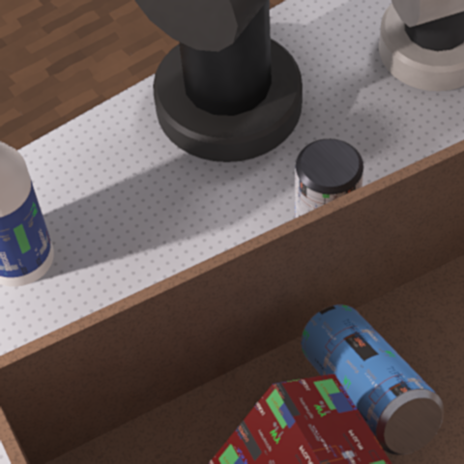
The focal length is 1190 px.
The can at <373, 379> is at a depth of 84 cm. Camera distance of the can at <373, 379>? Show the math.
Depth ≈ 84.0 cm (your figure)
Answer: 84.0 cm
